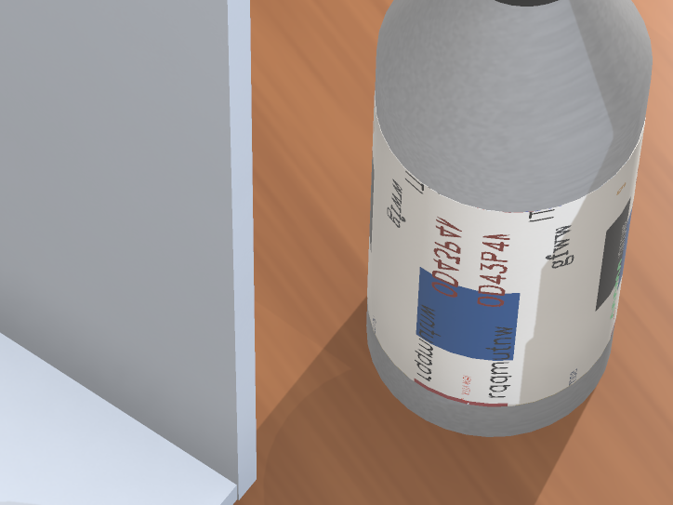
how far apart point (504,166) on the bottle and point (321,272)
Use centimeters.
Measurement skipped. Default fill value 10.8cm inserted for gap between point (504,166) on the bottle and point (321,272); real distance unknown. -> 13.4cm.
